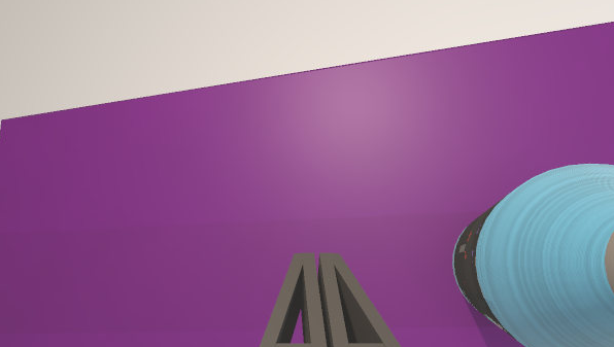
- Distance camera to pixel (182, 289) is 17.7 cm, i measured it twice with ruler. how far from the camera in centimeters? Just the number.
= 17.7
